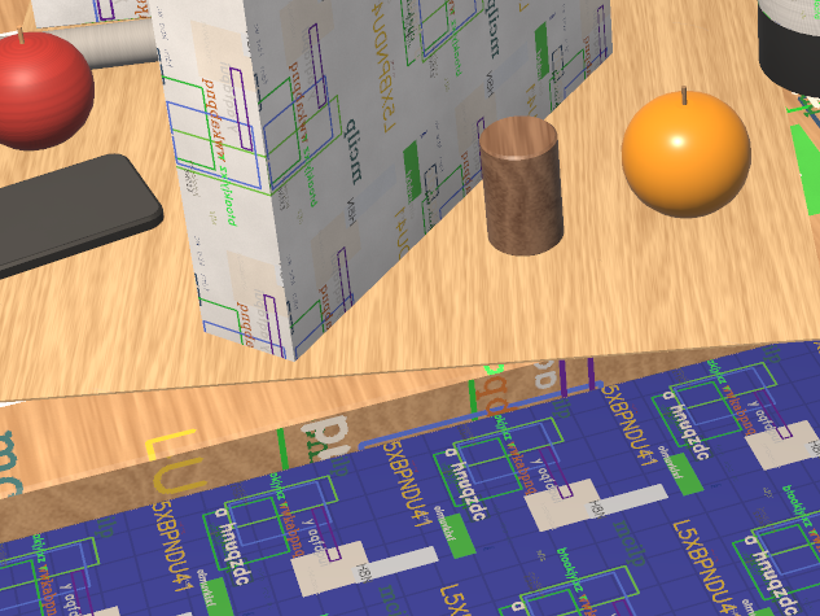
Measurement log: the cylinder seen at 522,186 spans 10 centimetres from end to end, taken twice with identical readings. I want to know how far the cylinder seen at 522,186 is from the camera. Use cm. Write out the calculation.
Actual span = 10.0 cm (your figure)
Opposite edges: (516, 116), (526, 255)
Apparent span = sqrt((526 - 516)^2 + (255 - 116)^2) = 139 px
Focal length ≈ 2480 px
Distance from the camera = focal length * actual span / apparent span = 2480 * 10.0 / 139 = 178.4 cm
